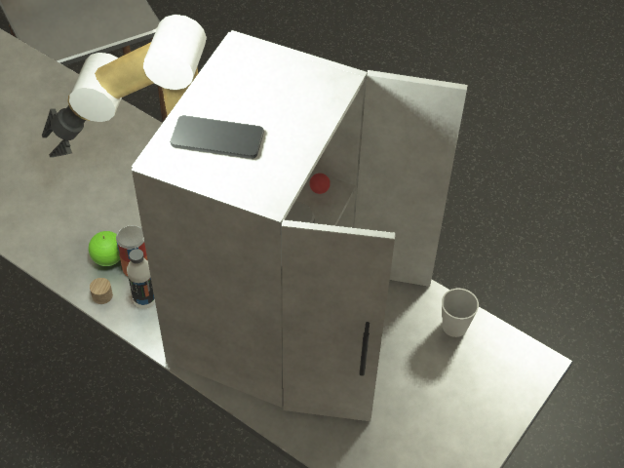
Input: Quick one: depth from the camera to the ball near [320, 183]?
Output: Maybe 2.12 meters.
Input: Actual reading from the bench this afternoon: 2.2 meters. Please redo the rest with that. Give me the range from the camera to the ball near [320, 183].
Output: That's 2.2 meters.
